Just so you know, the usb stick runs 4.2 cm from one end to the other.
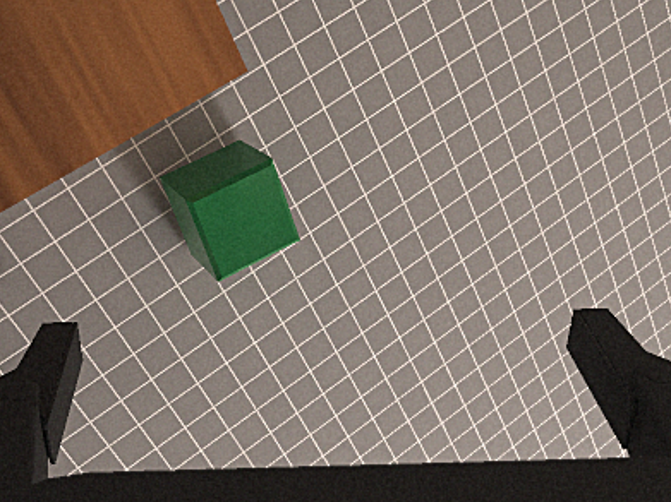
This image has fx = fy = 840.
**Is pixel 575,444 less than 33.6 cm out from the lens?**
yep

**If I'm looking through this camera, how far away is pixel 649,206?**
around 26.1 cm

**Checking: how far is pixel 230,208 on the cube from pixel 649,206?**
around 14.6 cm

